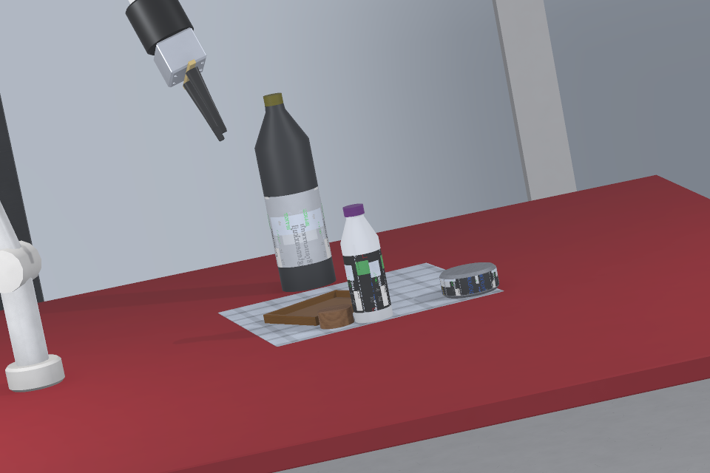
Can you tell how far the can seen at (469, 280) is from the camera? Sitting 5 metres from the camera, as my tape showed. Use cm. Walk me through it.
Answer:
Distance = 500.0 cm (from the question)
Answer: 500.0 cm
